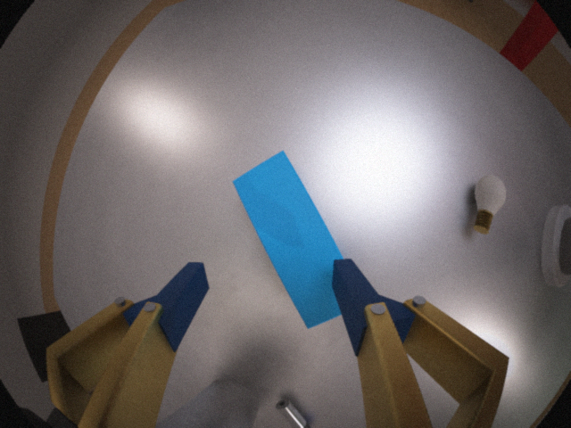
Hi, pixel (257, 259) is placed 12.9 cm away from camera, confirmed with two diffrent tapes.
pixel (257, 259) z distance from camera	12.9 cm
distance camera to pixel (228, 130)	14.2 cm
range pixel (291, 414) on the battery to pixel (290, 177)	17.1 cm
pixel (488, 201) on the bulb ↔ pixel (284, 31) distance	21.8 cm
